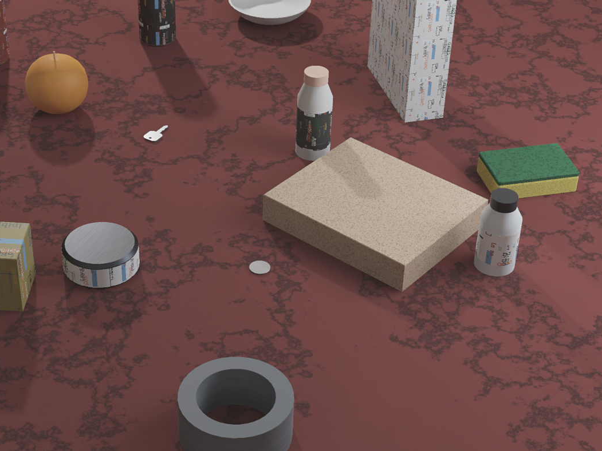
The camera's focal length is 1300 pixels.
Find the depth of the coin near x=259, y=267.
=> Approx. 146 cm
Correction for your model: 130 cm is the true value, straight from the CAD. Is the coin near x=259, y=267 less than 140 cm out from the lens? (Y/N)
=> Y
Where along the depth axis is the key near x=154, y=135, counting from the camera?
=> Approx. 149 cm
